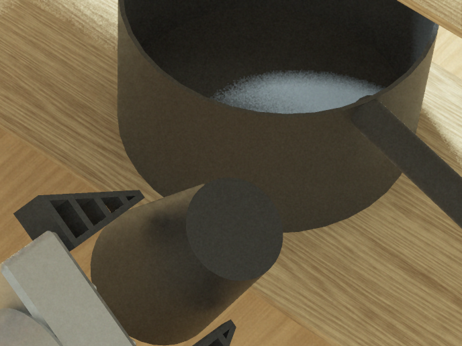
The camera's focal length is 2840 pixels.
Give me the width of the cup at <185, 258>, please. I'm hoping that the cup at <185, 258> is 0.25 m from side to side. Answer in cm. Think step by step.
Distance from the camera: about 144.6 cm
Edge pixels: (153, 201), (227, 306)
Size in pixels = sqrt((227 - 153)^2 + (306 - 201)^2) = 128 px
Actual size = distance from the camera * size in pixels / focal length = 144.6 * 128 / 2840 = 6.5 cm
